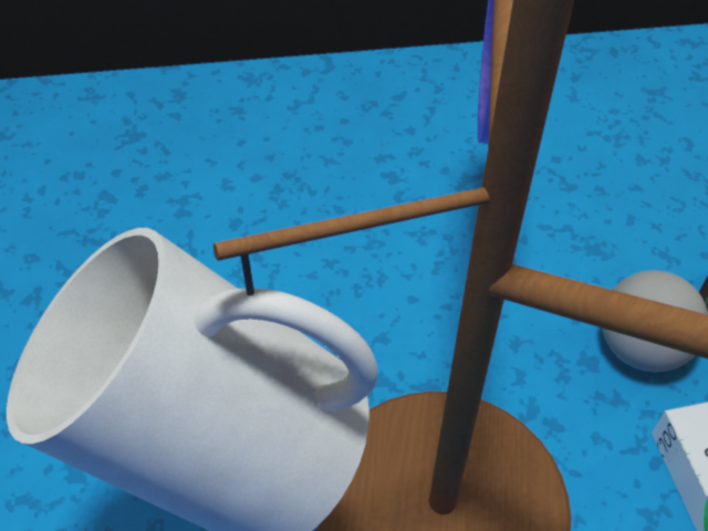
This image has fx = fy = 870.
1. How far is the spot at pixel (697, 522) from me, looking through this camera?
48.4 centimetres.
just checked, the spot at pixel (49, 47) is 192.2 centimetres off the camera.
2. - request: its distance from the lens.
192.2 centimetres.
